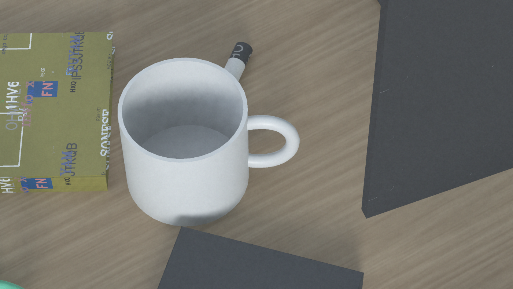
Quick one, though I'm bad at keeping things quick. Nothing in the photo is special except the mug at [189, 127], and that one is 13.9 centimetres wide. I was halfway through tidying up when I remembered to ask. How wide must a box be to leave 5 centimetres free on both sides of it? 23.9 centimetres.
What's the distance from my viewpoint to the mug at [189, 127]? About 134.8 centimetres.
